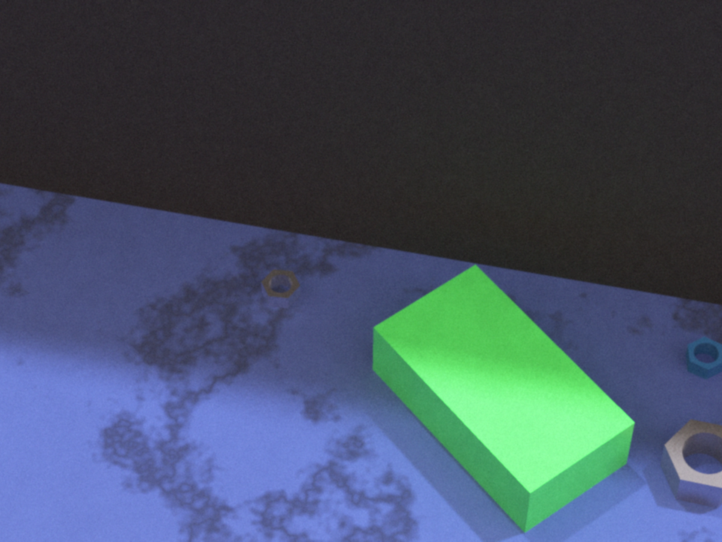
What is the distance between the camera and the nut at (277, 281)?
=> Depth: 59.6 cm.
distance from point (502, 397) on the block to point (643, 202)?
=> Close to 6.7 cm.
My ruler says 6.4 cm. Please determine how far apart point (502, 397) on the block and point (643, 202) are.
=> Straight line: 6.4 cm.
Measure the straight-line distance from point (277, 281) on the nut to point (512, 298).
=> 6.4 cm
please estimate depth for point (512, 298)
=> Depth: 57.3 cm.
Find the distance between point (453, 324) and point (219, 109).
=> Straight line: 8.3 cm.
